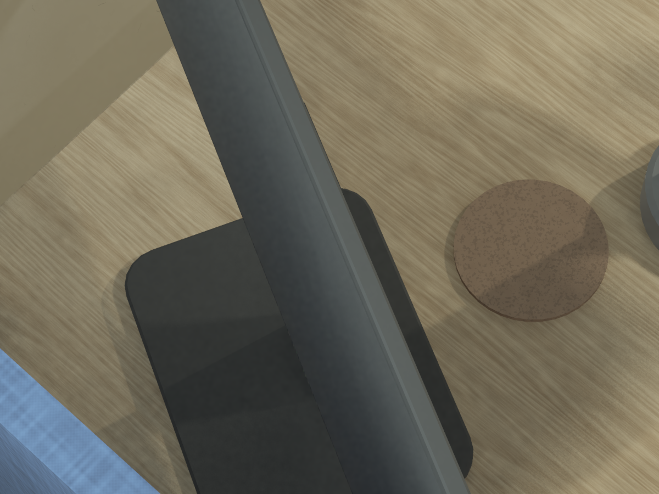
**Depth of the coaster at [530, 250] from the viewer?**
The distance from the camera to the coaster at [530, 250] is 117 cm.

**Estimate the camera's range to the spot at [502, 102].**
The camera sees the spot at [502, 102] at a depth of 122.2 cm.

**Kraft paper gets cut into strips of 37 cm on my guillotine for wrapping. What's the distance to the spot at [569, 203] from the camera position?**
The distance from the camera to the spot at [569, 203] is 118.4 cm.

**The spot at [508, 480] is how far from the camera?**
Measured from the camera, the spot at [508, 480] is 111 cm away.

